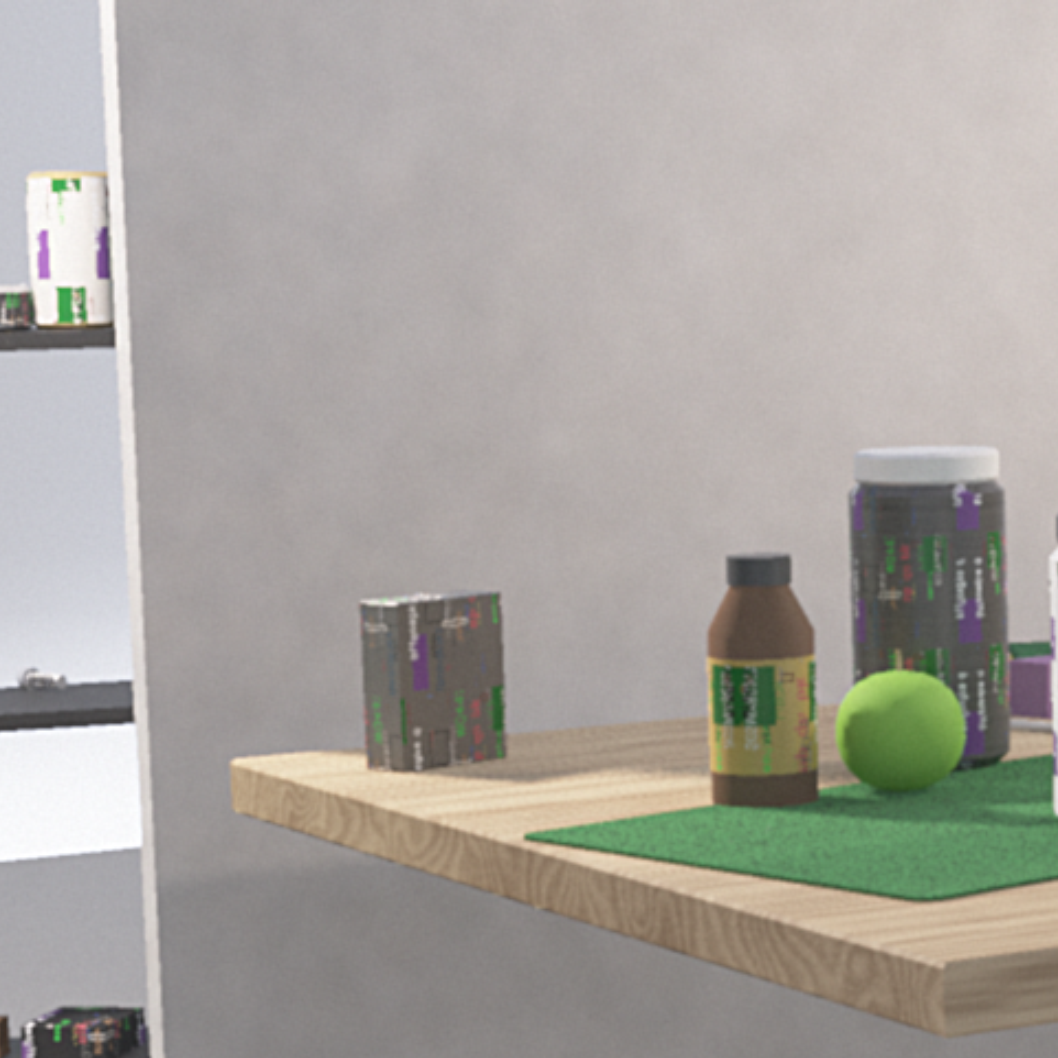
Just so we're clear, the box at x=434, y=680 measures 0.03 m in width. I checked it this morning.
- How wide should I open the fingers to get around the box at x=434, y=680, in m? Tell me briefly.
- The physical width of the box at x=434, y=680 comes out to 0.03 m.
